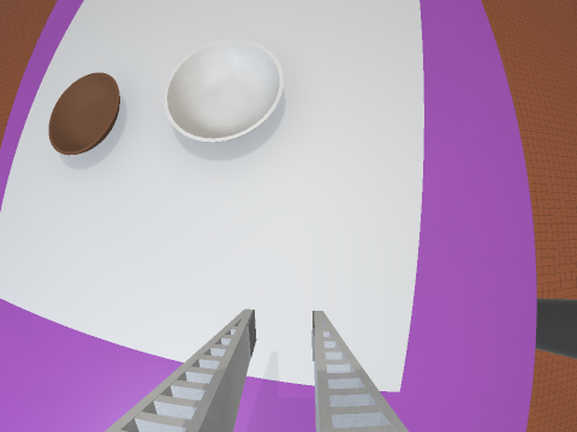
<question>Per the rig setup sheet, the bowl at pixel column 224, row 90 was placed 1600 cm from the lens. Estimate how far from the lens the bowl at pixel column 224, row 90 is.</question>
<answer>Roughly 27.9 cm. The 1600 cm figure must have the wrong number or unit.</answer>
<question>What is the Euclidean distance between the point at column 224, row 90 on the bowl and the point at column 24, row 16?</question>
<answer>~200.6 cm</answer>
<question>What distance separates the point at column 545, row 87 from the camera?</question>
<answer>Close to 97.4 cm.</answer>
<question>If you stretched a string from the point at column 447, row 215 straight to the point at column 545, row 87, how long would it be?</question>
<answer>Roughly 123.3 cm in a straight line.</answer>
